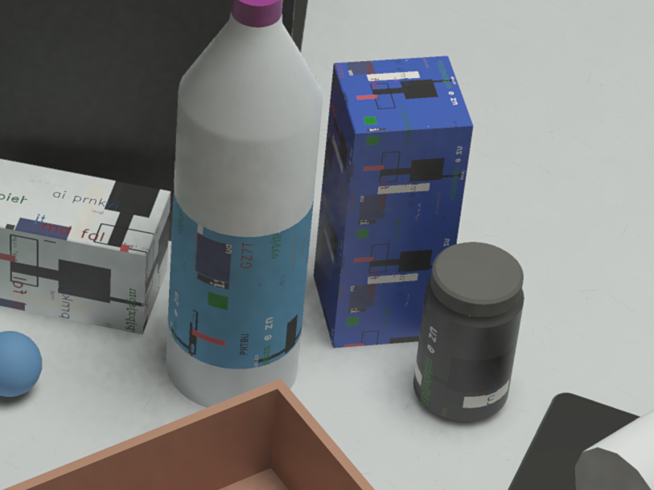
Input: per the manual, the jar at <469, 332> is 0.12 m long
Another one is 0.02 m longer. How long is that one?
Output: 0.14 m
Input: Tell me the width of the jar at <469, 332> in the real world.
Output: 0.06 m
